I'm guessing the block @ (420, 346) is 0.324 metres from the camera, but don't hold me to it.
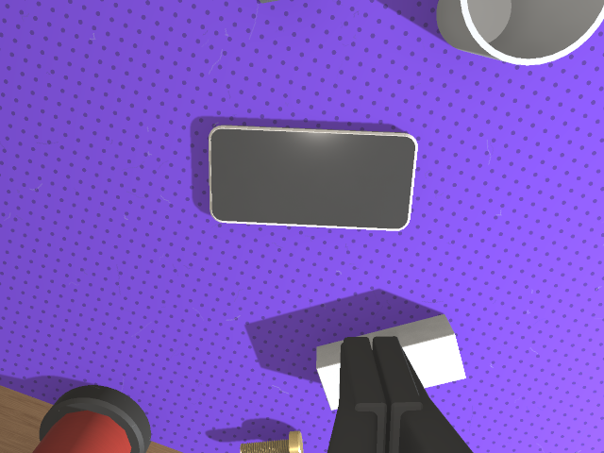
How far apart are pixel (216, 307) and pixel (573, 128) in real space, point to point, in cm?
29.3 cm
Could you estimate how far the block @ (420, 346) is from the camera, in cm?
35.7 cm
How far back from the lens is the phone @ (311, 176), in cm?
34.6 cm
